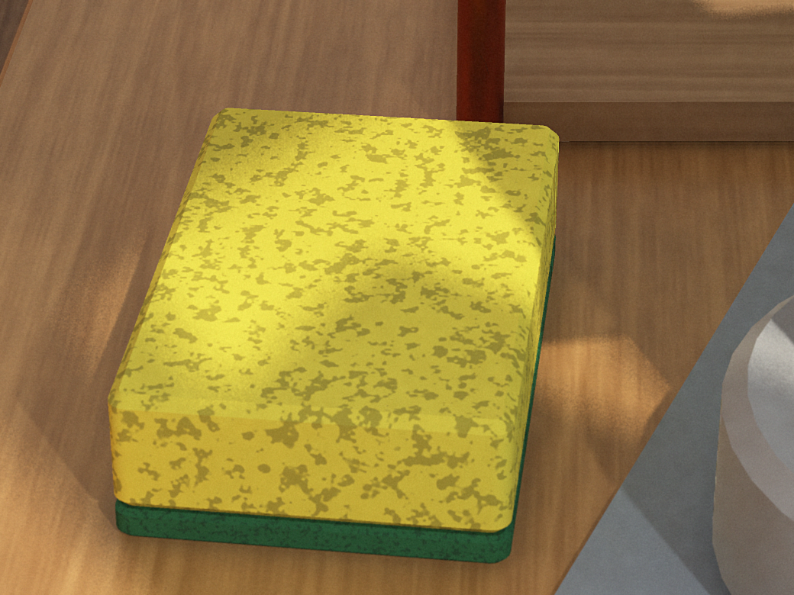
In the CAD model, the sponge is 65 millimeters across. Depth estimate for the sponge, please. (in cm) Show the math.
Real size = 6.5 cm (as stated)
Opposite edges: (138, 315), (540, 346)
Apparent size = √((540 - 138)² + (346 - 315)²) = 403 px
Focal length ≈ 2820 px
Depth = focal length · real size / apparent size = 2820 · 6.5 / 403 = 45.5 cm
